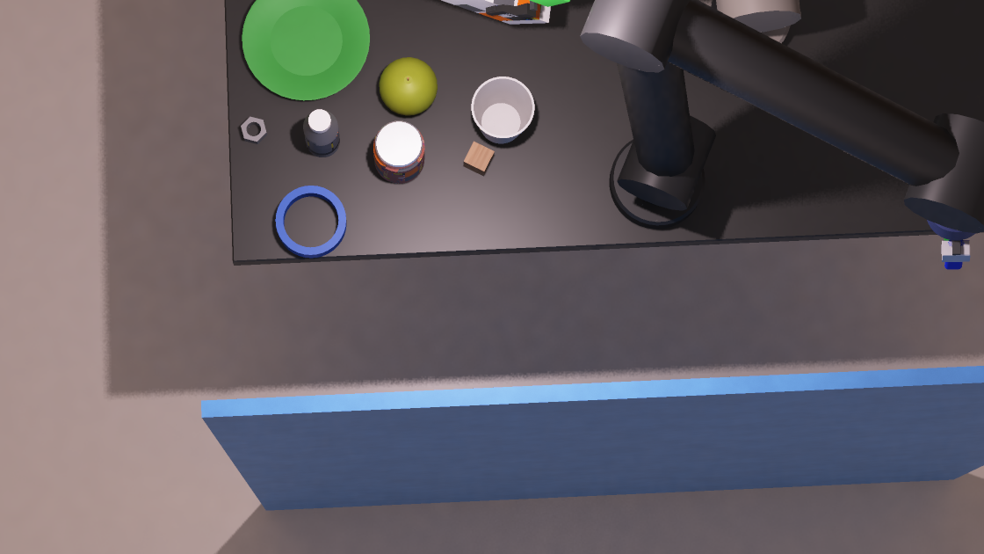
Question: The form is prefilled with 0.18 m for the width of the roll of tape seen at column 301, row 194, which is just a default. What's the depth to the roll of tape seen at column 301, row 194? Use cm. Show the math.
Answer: Physical span ≈ 9.5 cm
Edges: (276, 221), (345, 221)
Apparent span = 345 - 276 = 69 px
Focal length ≈ 2640 px
Depth = focal length × physical span / apparent span = 2640 × 9.5 / 69 = 363.5 cm
